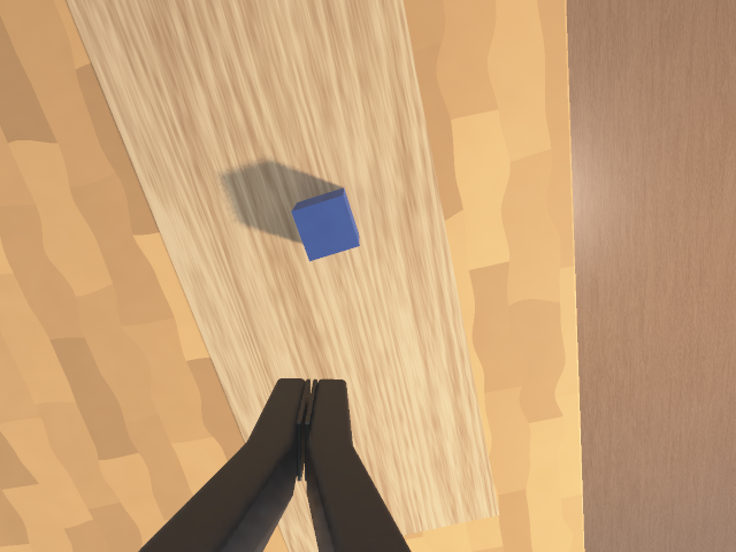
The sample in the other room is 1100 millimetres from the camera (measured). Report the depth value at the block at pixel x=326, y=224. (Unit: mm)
298
